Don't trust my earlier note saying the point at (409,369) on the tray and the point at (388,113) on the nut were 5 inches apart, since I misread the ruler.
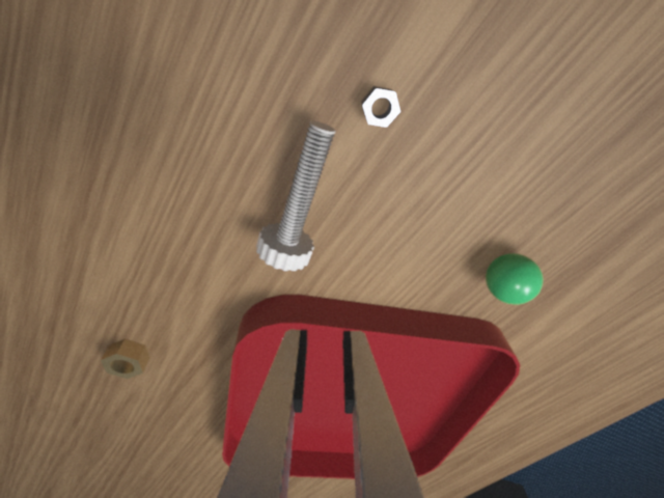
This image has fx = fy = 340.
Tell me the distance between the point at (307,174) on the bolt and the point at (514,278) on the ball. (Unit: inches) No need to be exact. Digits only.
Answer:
7
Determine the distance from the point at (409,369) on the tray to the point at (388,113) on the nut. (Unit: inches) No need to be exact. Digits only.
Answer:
10
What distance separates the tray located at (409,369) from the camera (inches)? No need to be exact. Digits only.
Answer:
14
